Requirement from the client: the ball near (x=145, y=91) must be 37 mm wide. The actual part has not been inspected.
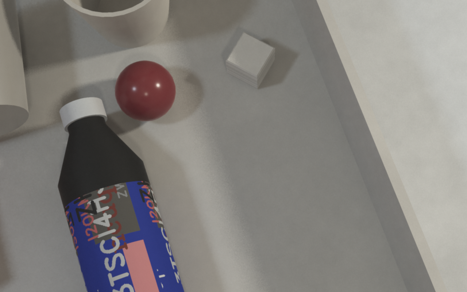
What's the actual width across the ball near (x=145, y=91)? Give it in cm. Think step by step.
Distance from the camera ≈ 48.5 cm
Endpoints: (118, 77), (172, 104)
Size in the image = √((172 - 118)² + (104 - 77)²) = 60 px
Focal length ≈ 700 px
Actual size = distance from the camera × size in the image / focal length = 48.5 × 60 / 700 = 4.2 cm
